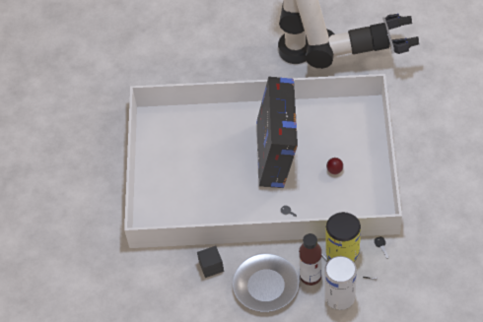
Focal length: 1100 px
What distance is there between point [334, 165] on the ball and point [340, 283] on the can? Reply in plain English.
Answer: 0.36 metres or so.
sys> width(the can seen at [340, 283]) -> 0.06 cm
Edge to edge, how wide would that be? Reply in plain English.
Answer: I think there's been a mix-up: it looks like 0.06 metres, not 0.06 cm.
